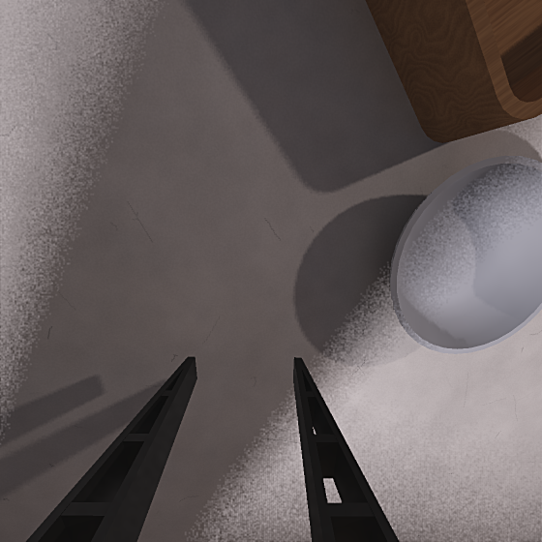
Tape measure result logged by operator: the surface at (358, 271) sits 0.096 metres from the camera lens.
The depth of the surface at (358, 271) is 0.096 metres.
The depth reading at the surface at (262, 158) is 0.08 metres.
